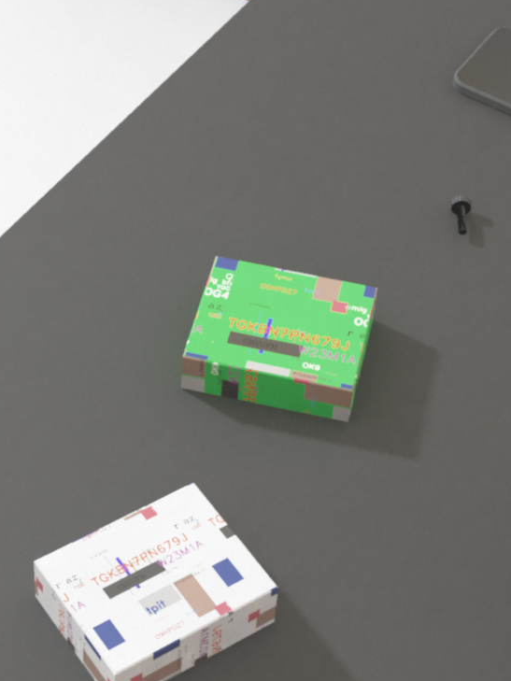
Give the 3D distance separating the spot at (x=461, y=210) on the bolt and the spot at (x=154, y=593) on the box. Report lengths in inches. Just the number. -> 13
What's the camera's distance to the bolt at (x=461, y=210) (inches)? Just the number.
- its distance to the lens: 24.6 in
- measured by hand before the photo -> 24.6
